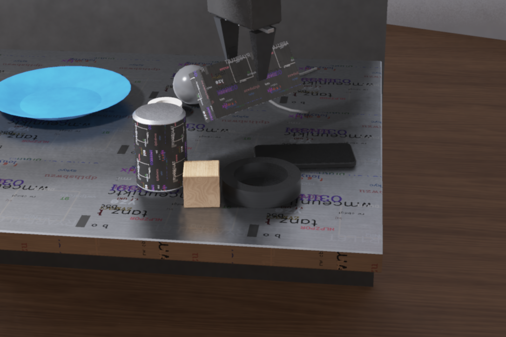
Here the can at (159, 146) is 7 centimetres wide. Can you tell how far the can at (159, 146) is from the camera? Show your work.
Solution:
Real size ~ 7.0 cm (your figure)
Endpoints: (134, 149), (186, 146)
Apparent size = sqrt((186 - 134)**2 + (149 - 146)**2) = 52 px
Focal length ~ 990 px
Depth = focal length * real size / apparent size = 990 * 7.0 / 52 = 133.3 cm
